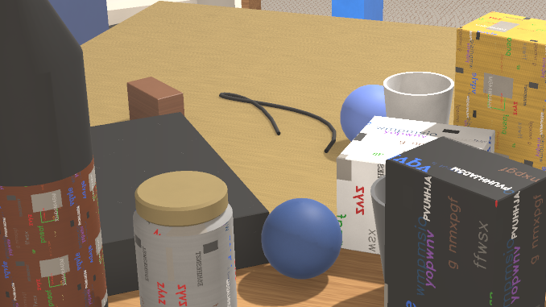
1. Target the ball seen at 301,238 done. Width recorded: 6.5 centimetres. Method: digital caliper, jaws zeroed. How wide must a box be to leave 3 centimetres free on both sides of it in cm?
12.5 centimetres.
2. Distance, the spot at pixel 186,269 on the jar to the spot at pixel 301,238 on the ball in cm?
14.6 centimetres.
